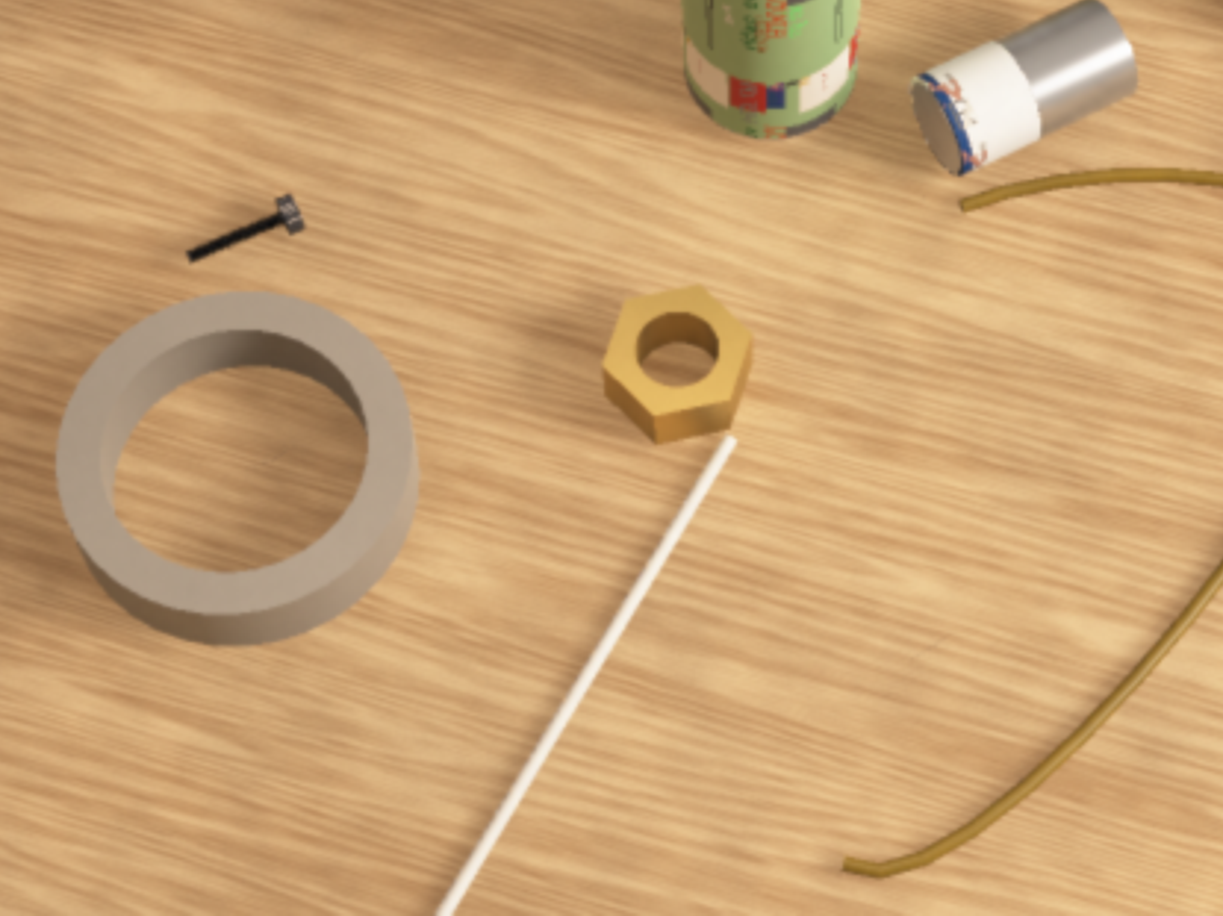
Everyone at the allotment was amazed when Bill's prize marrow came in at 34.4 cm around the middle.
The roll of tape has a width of 9.9 cm.
